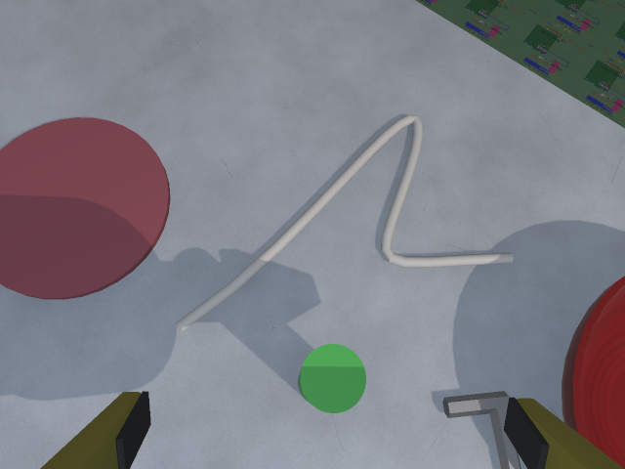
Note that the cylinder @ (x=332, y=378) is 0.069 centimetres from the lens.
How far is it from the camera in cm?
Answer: About 13.8 centimetres, going by the photo. Is 0.069 centimetres a typo?
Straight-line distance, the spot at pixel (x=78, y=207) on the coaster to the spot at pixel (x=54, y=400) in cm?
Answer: 9.5 centimetres
